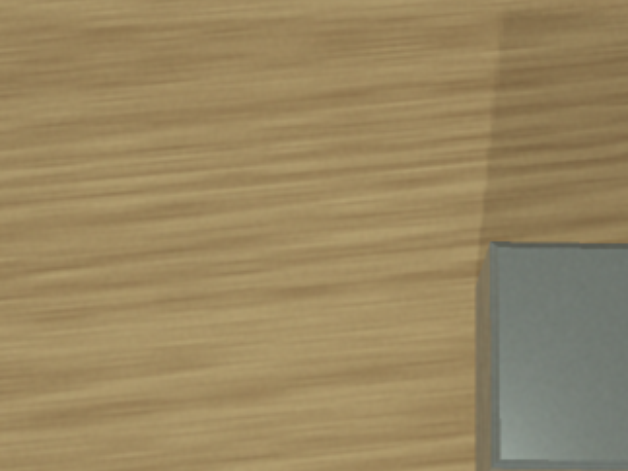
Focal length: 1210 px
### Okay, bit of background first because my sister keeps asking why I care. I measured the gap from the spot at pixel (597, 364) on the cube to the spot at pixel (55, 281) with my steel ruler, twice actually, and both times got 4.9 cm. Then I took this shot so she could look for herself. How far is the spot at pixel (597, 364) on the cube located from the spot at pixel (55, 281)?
4.9 cm

